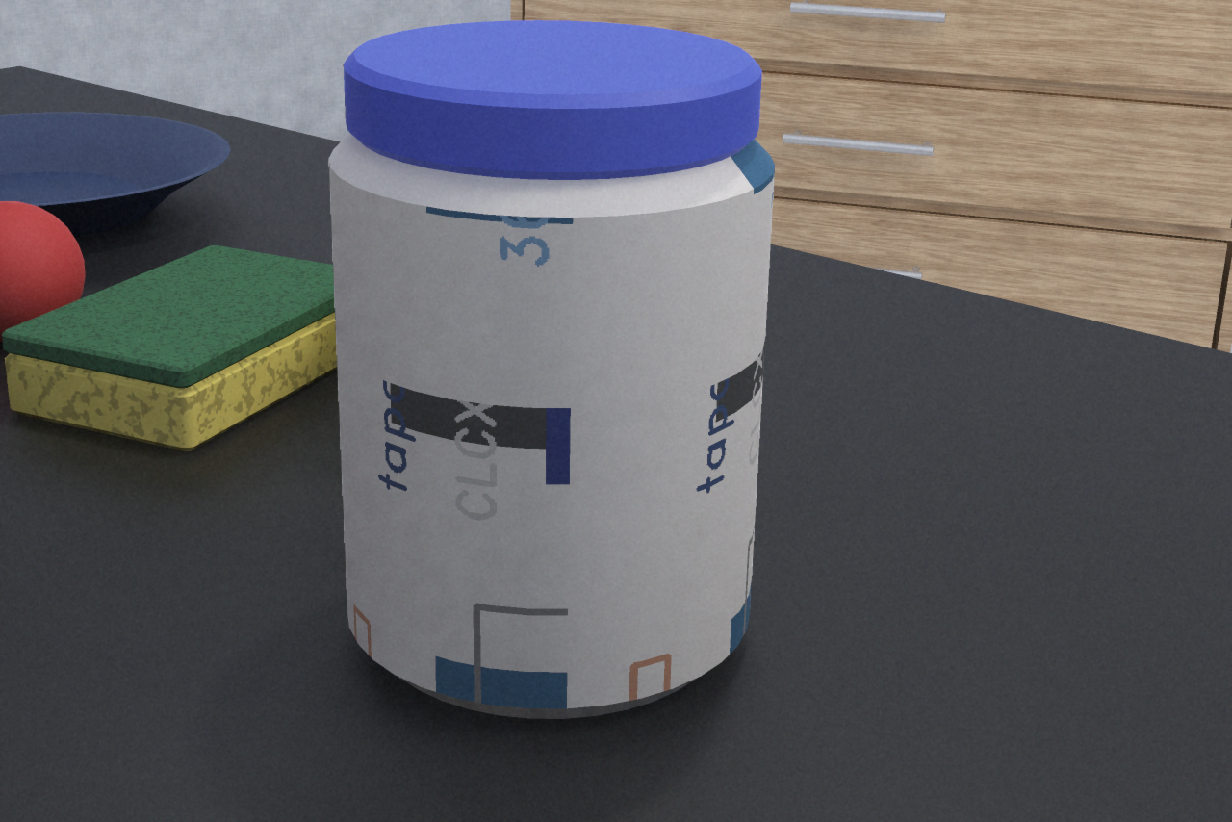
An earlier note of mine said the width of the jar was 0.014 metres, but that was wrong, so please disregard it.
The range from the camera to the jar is 0.308 metres.
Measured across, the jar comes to 0.082 metres.
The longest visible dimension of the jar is 0.14 metres.
